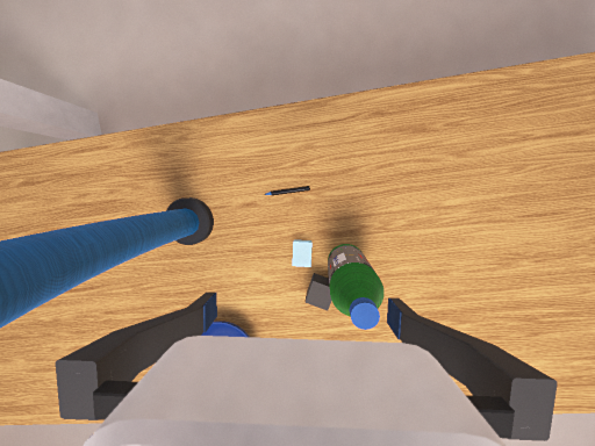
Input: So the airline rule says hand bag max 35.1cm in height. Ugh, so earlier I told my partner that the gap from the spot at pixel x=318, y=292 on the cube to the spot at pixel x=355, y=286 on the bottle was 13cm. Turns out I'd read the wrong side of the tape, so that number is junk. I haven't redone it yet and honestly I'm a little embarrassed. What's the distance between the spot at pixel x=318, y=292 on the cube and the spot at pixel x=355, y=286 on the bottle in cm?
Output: 14.6cm.
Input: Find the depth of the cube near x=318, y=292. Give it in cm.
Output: 42.3cm.
